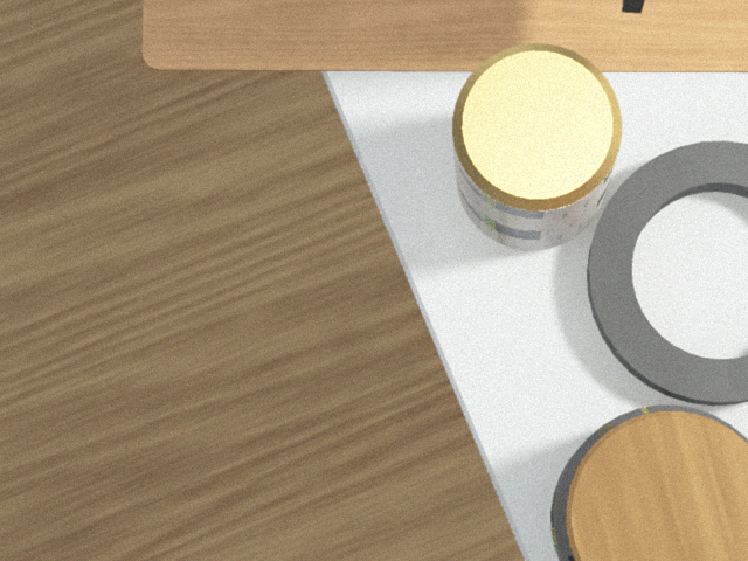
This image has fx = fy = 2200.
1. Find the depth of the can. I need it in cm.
84.5 cm
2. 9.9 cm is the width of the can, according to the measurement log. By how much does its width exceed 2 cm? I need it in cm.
7.9 cm
